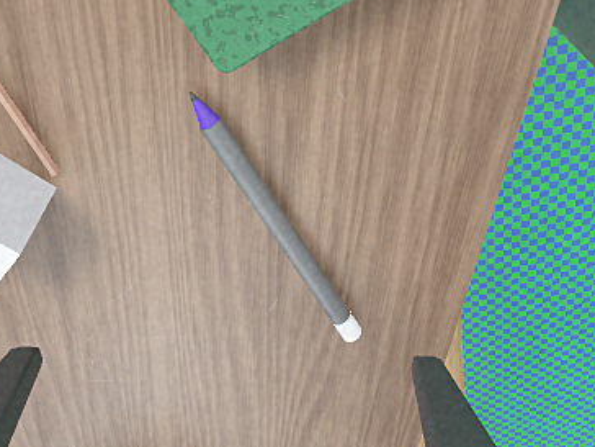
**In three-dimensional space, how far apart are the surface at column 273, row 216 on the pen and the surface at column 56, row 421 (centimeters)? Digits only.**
16.6

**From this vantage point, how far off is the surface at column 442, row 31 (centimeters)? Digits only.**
18

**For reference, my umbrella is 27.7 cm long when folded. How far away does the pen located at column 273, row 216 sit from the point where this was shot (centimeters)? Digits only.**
21.1

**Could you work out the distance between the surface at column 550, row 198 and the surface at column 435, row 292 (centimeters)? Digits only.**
81.4

